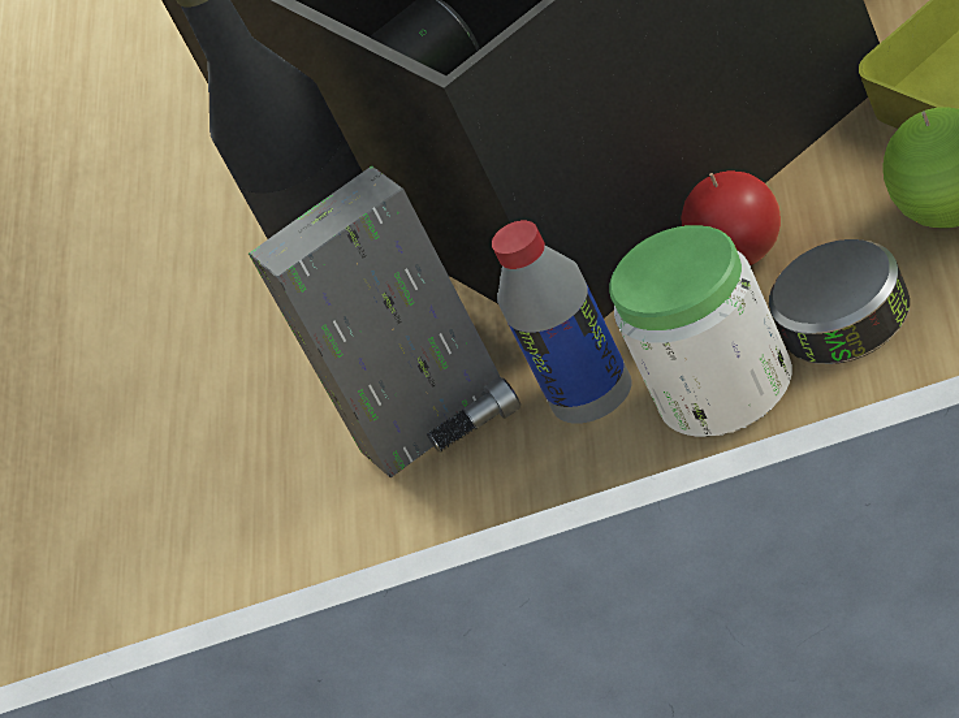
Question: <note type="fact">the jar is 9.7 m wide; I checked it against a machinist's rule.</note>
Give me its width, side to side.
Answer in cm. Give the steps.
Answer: 9.7 m can't be right, so I'll go by the picture.
Distance from the camera ~ 204.3 cm
Edges: (636, 361), (764, 300)
Size in pixels = sqrt((764 - 636)**2 + (361 - 300)**2) = 142 px
Focal length ~ 3350 px
Real size = distance from the camera * size in pixels / focal length = 204.3 * 142 / 3350 = 8.7 cm
